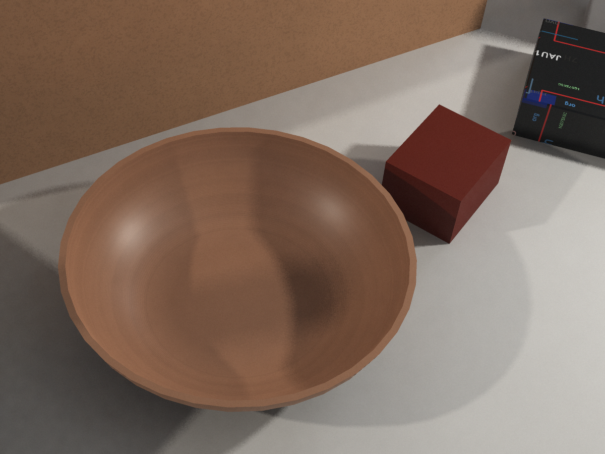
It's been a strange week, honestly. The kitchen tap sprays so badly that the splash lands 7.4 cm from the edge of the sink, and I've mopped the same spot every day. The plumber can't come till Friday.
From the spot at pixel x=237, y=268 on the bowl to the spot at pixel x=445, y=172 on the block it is 10.9 cm.
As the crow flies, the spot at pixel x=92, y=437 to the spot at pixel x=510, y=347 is 18.8 cm.
